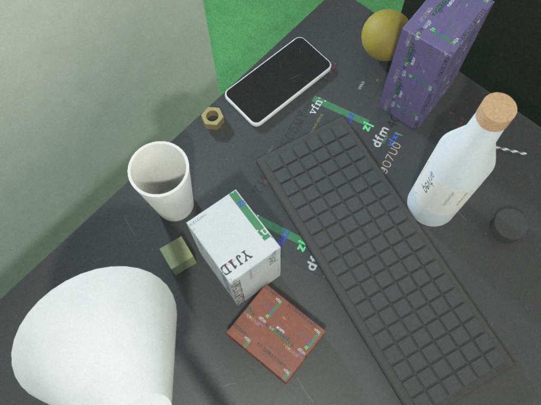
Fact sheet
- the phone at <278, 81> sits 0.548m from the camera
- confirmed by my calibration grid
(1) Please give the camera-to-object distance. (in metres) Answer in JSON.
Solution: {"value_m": 0.548}
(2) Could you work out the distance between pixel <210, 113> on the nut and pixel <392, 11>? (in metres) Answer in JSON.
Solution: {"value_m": 0.196}
